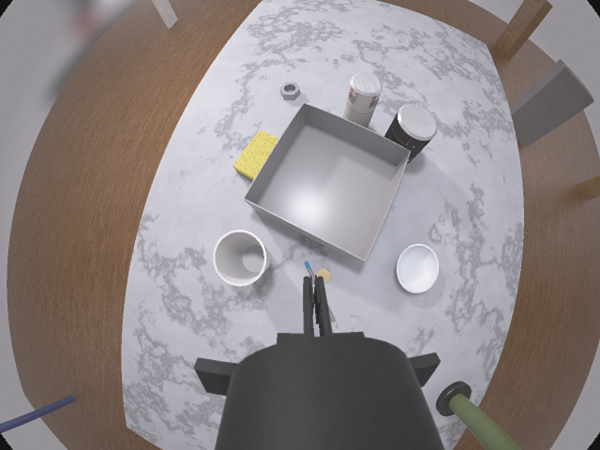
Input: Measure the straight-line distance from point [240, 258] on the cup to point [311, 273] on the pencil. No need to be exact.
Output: 13 cm
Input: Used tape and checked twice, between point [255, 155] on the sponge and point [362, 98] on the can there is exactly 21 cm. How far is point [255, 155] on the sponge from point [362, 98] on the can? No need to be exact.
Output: 21 cm
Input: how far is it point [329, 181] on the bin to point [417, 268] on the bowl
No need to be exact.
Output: 23 cm
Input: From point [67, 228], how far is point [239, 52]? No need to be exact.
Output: 214 cm
